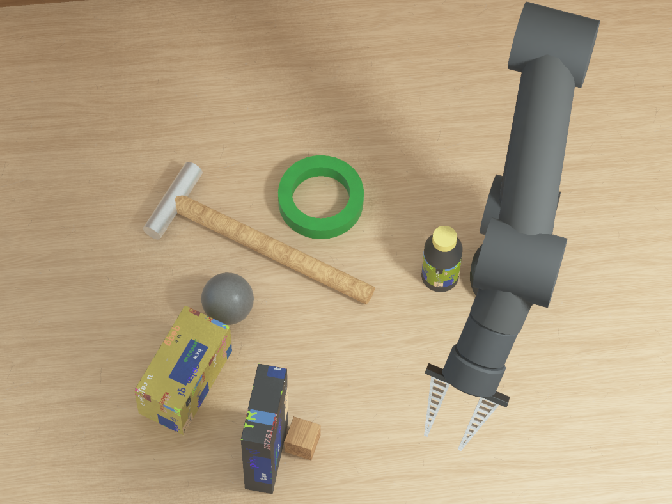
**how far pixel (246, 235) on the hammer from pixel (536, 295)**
0.64 m.

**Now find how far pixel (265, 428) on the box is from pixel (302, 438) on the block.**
0.14 m.

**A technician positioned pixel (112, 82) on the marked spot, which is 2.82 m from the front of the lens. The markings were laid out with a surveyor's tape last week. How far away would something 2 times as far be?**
5.64 m.

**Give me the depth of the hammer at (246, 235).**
2.69 m.

